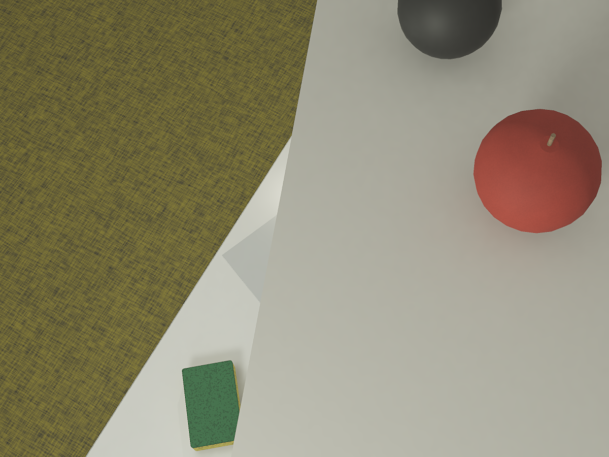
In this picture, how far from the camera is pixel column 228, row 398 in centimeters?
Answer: 115.6 cm
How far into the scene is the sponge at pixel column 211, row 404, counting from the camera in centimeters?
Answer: 115.4 cm
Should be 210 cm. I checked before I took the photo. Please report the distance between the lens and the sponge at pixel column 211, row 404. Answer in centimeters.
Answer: 210 cm
